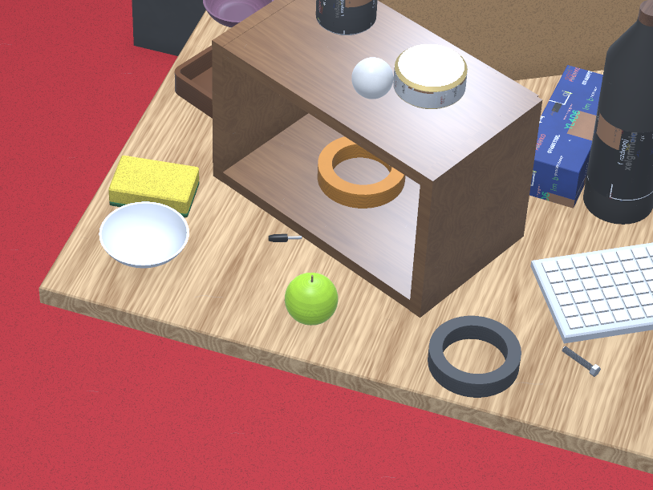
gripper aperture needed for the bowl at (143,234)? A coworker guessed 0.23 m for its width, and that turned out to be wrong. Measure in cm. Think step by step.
Depth ≈ 260.3 cm
Endpoints: (99, 239), (189, 230)
Apparent size = sqrt((189 - 99)^2 + (239 - 230)^2) = 90 px
Focal length ≈ 2100 px
True size = depth * apparent size / focal length = 260.3 * 90 / 2100 = 11.2 cm
